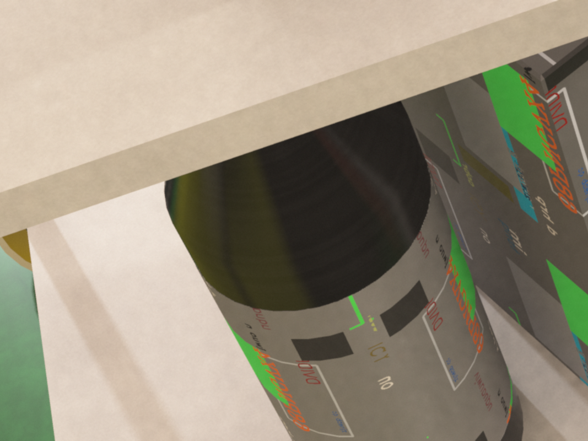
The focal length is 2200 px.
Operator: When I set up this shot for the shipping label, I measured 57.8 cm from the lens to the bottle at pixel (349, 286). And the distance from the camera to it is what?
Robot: 57.8 cm
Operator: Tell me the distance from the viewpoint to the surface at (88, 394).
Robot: 74.3 cm
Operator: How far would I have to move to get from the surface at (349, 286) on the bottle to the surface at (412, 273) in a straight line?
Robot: 2.1 cm
